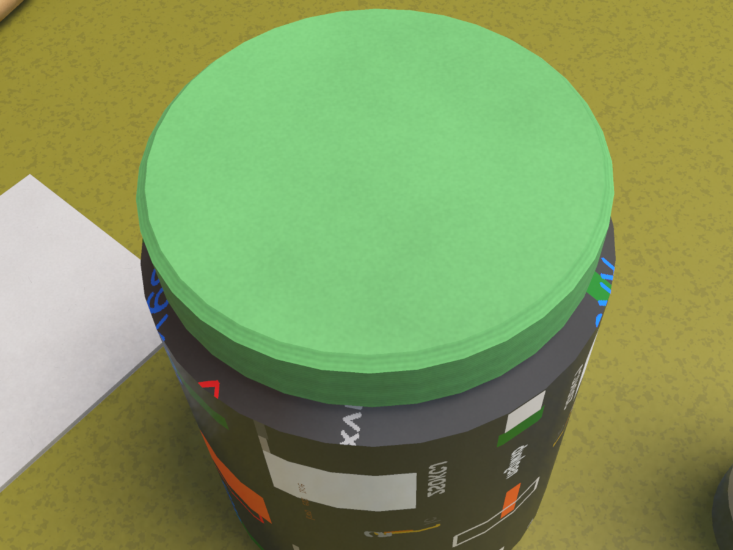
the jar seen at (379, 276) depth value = 14.2 centimeters
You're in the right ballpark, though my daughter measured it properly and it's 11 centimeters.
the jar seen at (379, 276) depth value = 11 centimeters
